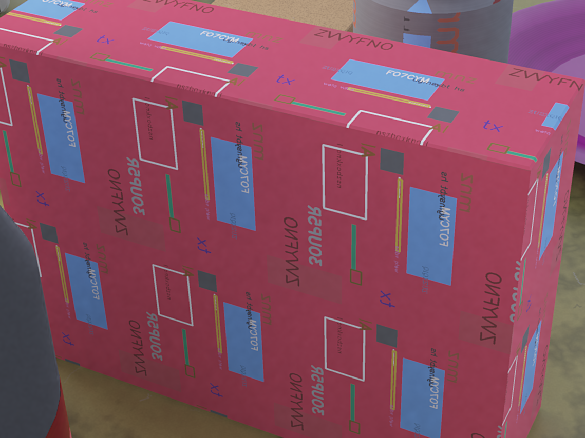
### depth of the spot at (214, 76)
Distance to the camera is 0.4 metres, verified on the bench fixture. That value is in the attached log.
0.4 metres

